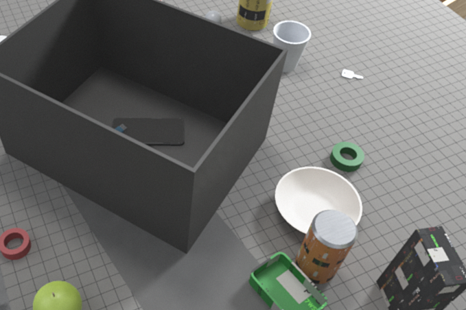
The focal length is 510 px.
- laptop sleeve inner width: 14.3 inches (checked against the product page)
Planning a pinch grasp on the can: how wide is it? 2.4 inches
